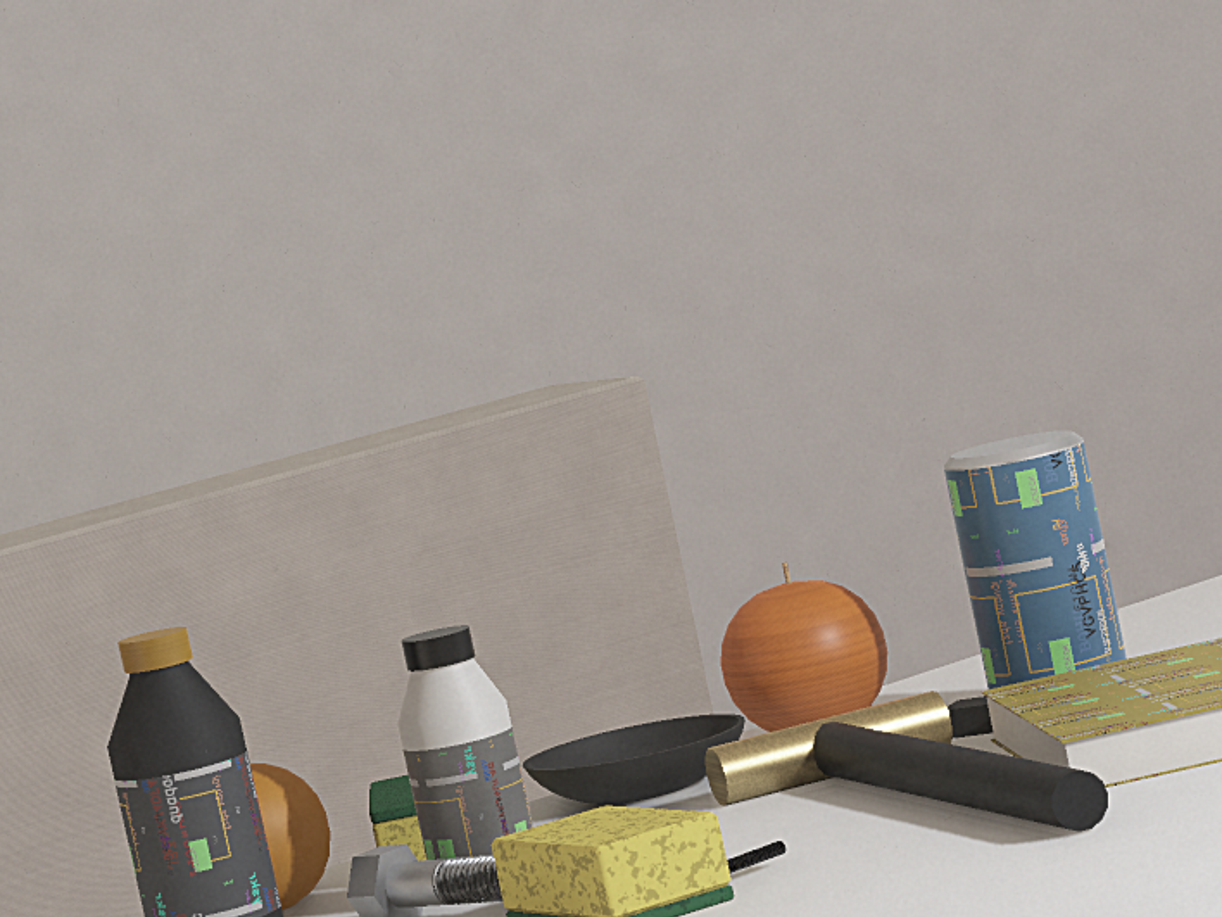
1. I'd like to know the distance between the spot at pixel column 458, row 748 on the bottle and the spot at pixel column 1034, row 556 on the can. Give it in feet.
about 1.1 ft
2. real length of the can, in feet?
about 0.4 ft
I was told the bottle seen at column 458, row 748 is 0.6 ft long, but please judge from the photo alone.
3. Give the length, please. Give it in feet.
about 0.3 ft
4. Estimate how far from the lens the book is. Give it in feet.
about 7.8 ft
